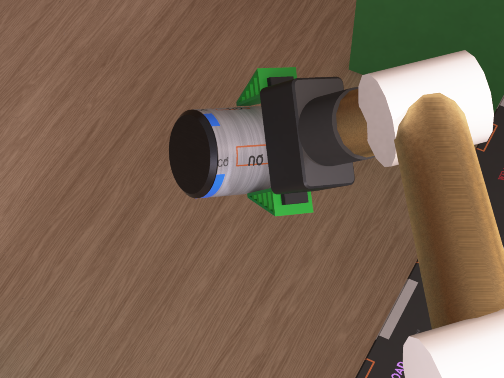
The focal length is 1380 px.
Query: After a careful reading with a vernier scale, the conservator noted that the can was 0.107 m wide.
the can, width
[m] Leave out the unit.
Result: 0.107
